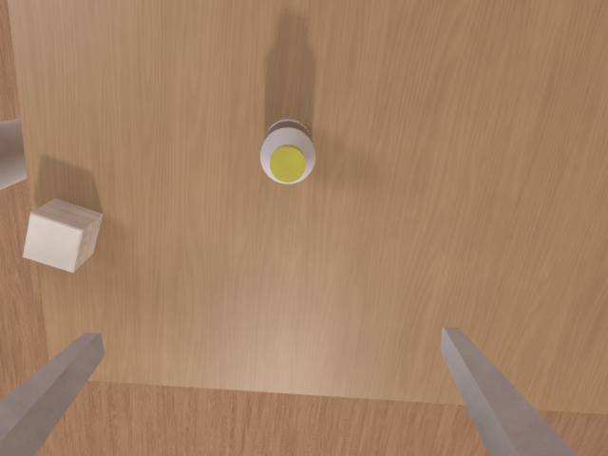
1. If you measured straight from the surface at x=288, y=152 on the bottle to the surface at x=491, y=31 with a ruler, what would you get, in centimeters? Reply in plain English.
The segment joining the surface at x=288, y=152 on the bottle and the surface at x=491, y=31 has a length of 24.9 centimetres.
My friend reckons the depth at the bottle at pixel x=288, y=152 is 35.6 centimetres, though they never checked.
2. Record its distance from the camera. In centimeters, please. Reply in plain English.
The bottle at pixel x=288, y=152 is at a depth of 35.3 centimetres.
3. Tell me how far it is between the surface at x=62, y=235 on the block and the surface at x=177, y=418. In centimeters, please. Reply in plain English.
The 3D distance between the surface at x=62, y=235 on the block and the surface at x=177, y=418 comes to 147.7 centimetres.
